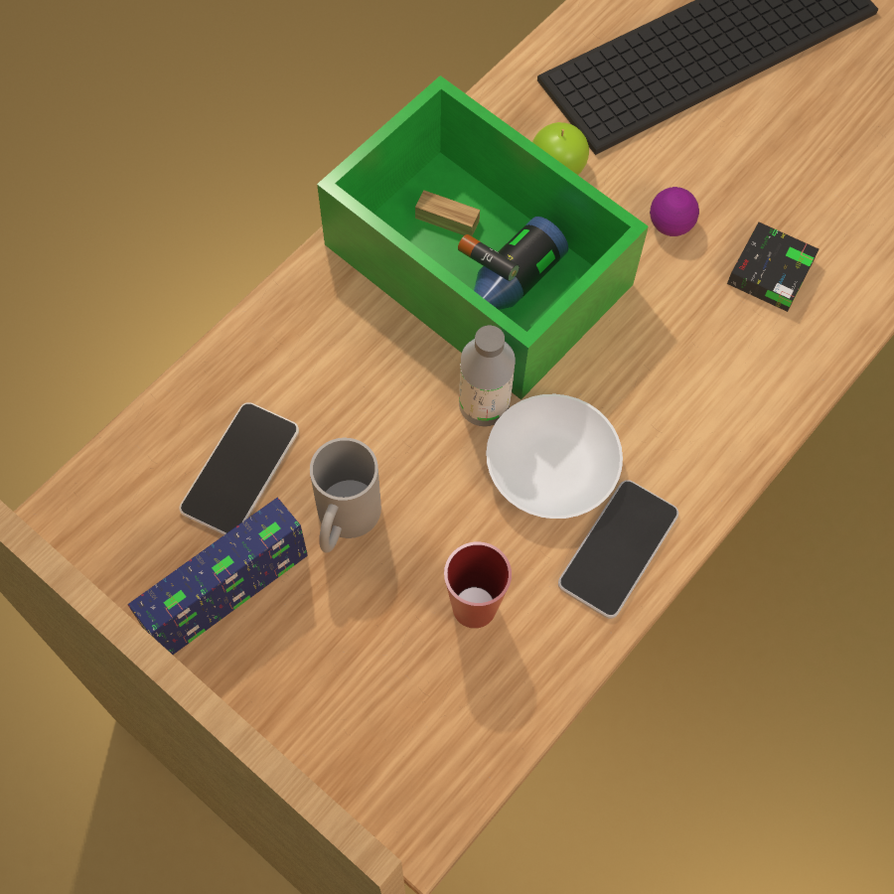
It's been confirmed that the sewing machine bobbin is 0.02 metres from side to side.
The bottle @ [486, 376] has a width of 0.06 metres.
